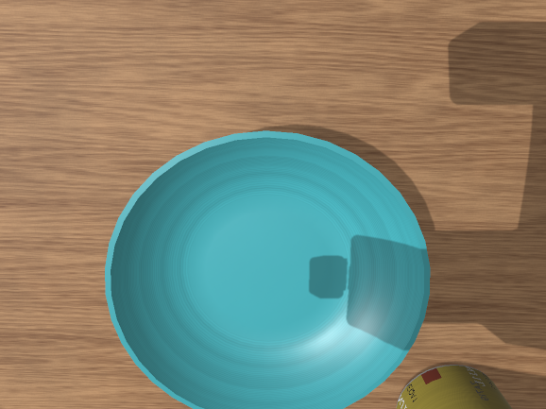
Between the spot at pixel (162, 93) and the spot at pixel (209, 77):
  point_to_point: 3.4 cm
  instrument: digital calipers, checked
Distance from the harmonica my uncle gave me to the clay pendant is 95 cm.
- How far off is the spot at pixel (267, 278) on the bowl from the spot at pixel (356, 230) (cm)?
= 7.6
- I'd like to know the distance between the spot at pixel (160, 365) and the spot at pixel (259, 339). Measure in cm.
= 7.7
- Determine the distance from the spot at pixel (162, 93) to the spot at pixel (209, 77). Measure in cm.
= 3.4
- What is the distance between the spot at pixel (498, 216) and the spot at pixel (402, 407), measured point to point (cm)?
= 16.8
